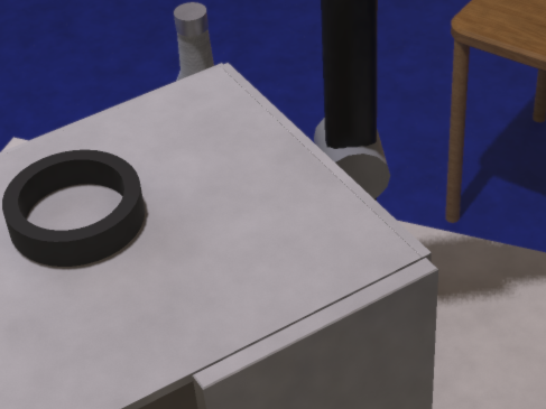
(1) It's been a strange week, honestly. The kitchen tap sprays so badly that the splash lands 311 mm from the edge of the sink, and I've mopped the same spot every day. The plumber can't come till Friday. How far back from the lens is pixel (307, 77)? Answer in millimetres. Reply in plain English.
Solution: About 2741 mm.
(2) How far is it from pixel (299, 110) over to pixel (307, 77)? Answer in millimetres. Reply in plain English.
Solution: I'd say 125 mm.
